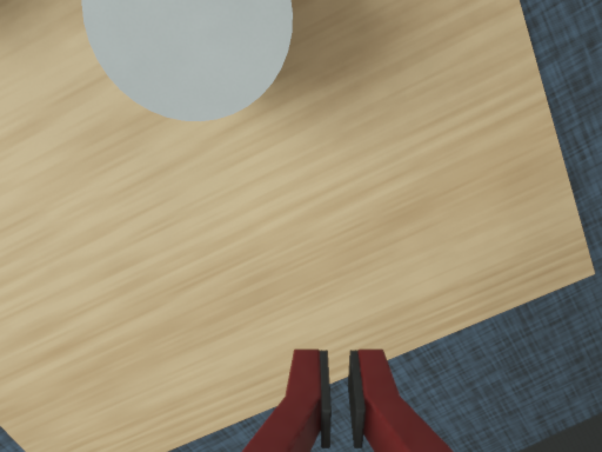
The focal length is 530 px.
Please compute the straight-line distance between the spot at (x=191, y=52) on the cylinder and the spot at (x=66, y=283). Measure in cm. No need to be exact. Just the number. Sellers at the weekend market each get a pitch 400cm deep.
15

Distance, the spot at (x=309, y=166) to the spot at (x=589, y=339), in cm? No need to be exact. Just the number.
18

